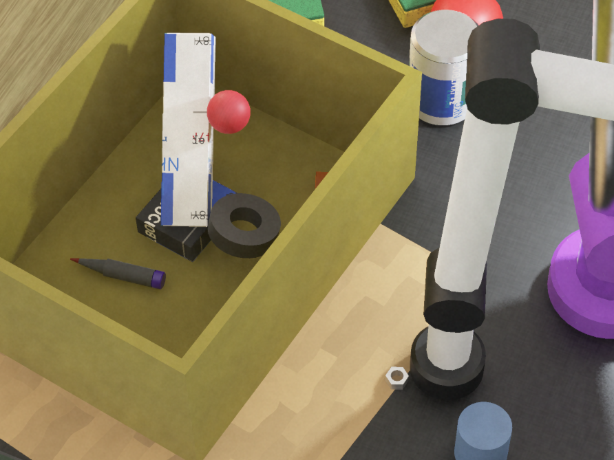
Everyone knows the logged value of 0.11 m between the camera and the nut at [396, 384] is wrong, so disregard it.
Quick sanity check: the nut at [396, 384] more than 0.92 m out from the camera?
Yes.
